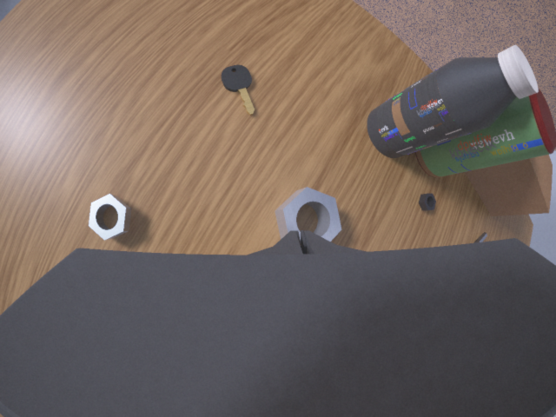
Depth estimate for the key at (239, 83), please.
~17.8 cm
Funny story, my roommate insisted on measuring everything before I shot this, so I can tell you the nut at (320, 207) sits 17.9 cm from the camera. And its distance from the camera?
17.9 cm
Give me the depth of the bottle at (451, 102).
~12.4 cm
